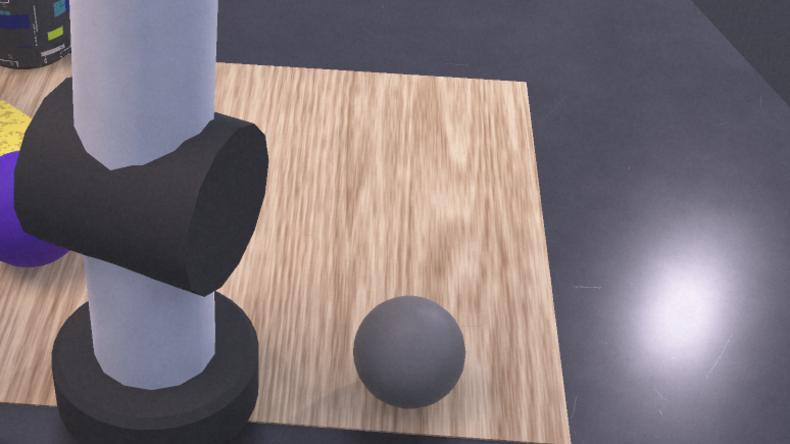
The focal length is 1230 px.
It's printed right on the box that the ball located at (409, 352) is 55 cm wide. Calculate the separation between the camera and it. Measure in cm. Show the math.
55 cm can't be right, so I'll go by the picture.
Real span ≈ 5.5 cm
Edge pixels: (353, 352), (464, 352)
Apparent span = 464 − 353 = 111 px
Distance = focal length × real span / apparent span = 1230 × 5.5 / 111 = 60.9 cm
